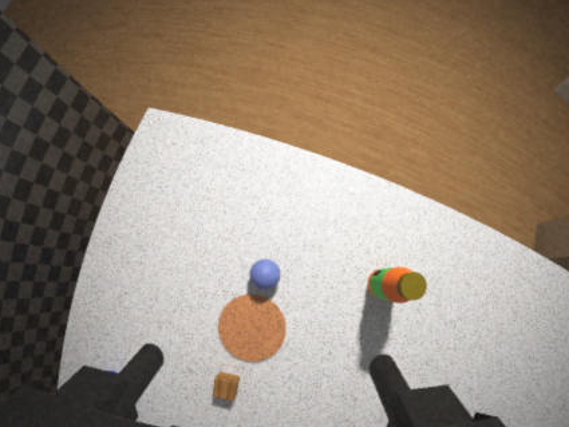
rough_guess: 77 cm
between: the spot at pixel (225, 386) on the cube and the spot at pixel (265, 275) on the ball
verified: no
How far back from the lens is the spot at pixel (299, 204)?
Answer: 43.6 cm
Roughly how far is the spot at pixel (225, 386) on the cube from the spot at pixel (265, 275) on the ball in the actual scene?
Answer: 17.2 cm
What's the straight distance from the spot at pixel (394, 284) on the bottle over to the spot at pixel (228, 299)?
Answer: 23.7 cm
